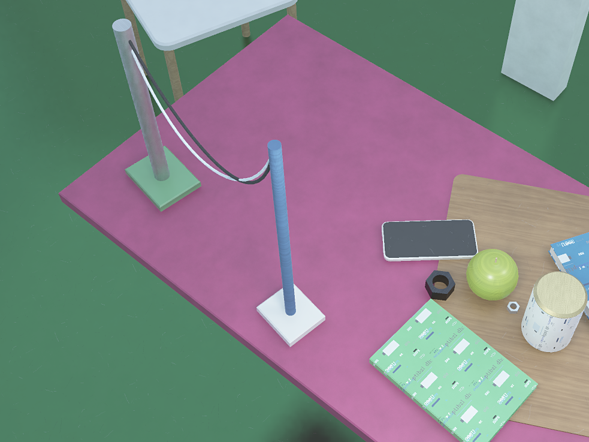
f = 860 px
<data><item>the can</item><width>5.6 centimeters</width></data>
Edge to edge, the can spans 5.6 centimeters.
